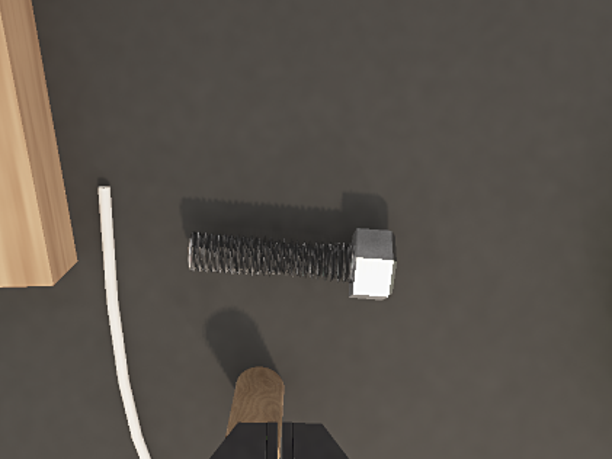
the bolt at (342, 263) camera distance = 23.1cm
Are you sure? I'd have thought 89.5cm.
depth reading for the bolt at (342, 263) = 23.1cm
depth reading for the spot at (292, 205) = 24.1cm
